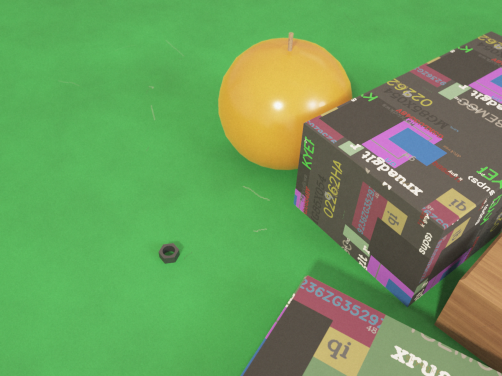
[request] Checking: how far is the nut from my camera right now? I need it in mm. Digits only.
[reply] 271
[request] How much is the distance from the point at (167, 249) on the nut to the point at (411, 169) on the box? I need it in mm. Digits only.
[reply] 134
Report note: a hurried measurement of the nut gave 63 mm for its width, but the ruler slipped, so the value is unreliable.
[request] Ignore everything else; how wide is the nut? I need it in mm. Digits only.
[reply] 11
